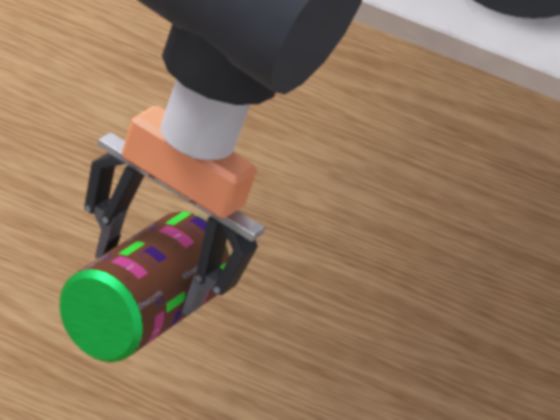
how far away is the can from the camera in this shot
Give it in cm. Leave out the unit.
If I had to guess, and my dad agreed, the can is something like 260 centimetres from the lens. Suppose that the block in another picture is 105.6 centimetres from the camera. 205
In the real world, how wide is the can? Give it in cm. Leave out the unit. 6
